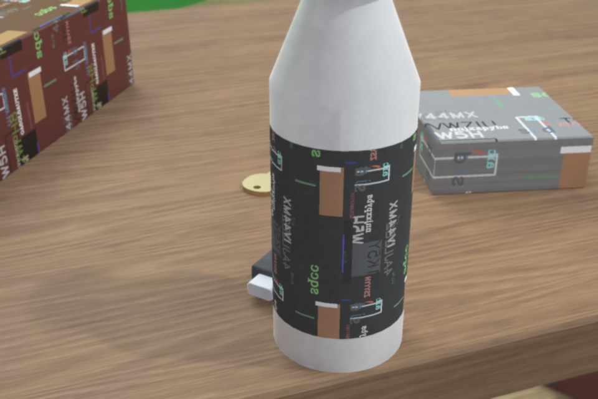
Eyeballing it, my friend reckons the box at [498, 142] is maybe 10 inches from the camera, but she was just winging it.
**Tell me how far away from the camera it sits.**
approximately 15.8 inches

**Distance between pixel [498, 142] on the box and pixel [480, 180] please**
approximately 0.9 inches

